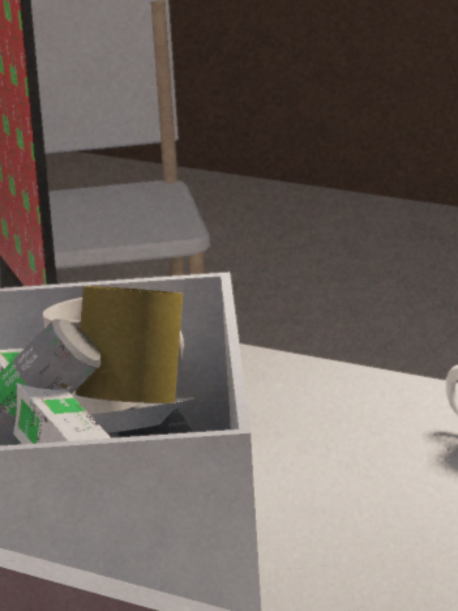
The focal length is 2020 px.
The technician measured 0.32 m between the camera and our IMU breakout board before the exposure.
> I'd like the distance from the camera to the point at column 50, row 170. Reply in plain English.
The distance from the camera to the point at column 50, row 170 is 5.9 m.
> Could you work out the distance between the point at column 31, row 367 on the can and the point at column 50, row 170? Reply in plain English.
Taking depth into account, the point at column 31, row 367 on the can and the point at column 50, row 170 are 4.32 m apart.
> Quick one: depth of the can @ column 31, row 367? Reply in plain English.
The camera is separated from the can @ column 31, row 367 by 1.62 m.
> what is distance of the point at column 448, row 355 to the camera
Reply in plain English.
Measured from the camera, the point at column 448, row 355 is 4.29 m away.
